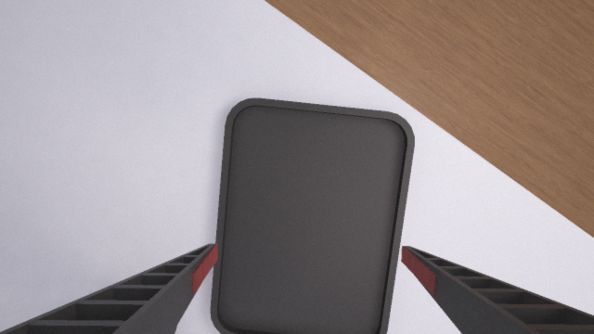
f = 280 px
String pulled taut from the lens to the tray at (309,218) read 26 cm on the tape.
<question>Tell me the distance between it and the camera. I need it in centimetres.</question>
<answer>26 cm</answer>
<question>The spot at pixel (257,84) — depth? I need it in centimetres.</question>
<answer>25.2 cm</answer>
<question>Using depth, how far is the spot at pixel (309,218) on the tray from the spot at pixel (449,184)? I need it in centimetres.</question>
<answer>13.1 cm</answer>
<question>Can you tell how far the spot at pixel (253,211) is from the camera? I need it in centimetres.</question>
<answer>26 cm</answer>
